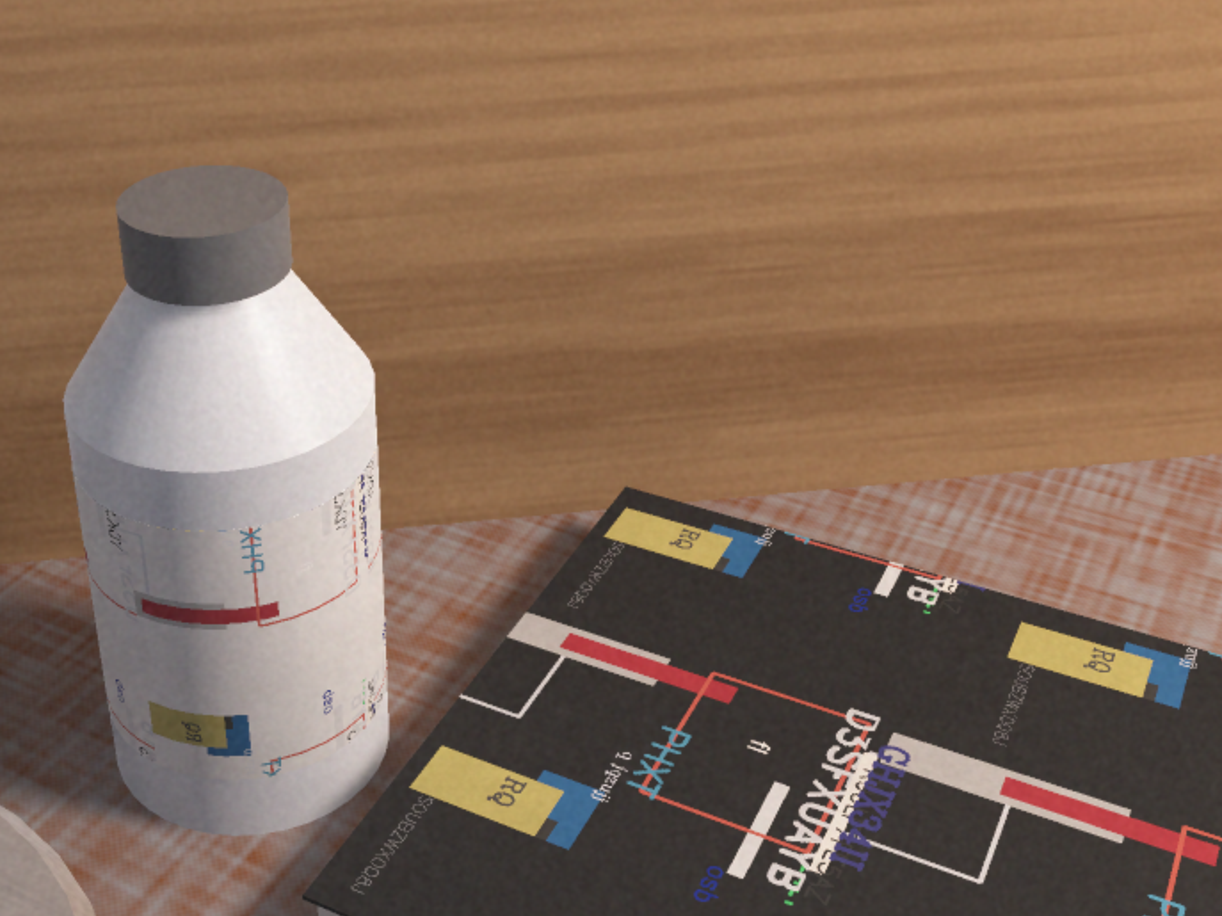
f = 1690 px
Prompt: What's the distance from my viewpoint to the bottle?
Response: 29.5 centimetres

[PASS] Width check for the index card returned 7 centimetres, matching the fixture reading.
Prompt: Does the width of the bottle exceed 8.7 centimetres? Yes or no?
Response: no

